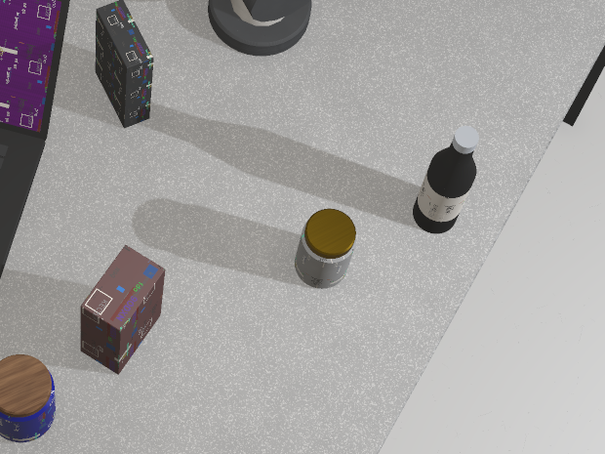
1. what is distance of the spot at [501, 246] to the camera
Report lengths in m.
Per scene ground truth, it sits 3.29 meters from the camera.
3.29 meters
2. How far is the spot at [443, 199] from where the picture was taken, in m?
2.38 meters
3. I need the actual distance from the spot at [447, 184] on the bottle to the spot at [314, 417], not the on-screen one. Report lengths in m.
0.34 meters
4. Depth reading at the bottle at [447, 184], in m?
2.34 meters
